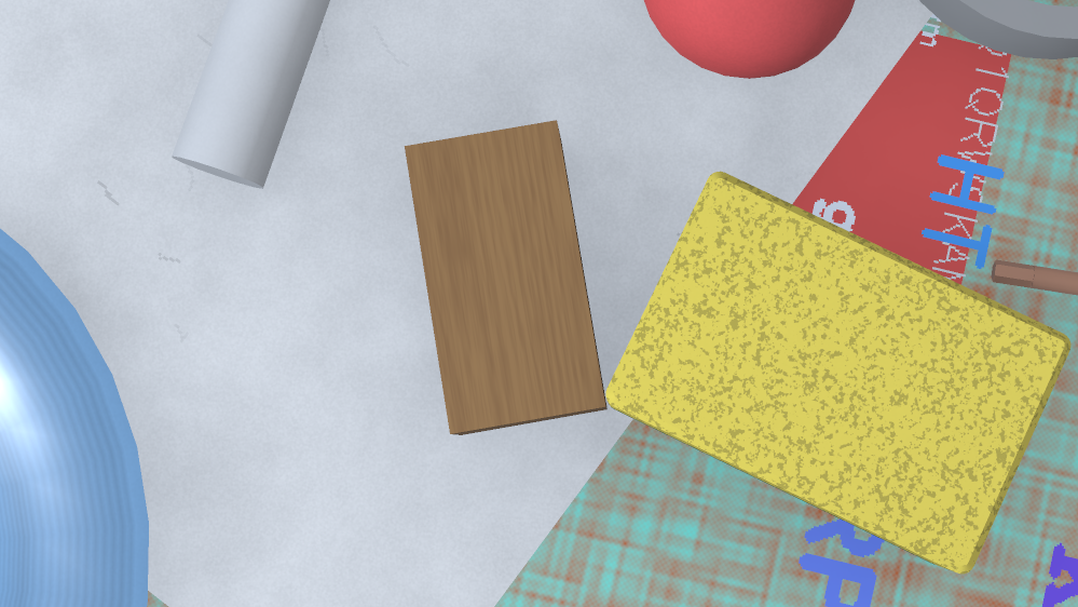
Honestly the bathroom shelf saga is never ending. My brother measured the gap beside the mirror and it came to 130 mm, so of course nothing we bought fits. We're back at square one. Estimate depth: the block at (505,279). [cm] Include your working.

Real size ~ 7.4 cm
Edges: (479, 133), (528, 422)
Size in pixels = sqrt((528 - 479)**2 + (422 - 133)**2) = 293 px
Focal length ~ 1750 px
Depth = focal length * real size / size in pixels = 1750 * 7.4 / 293 = 44.2 cm
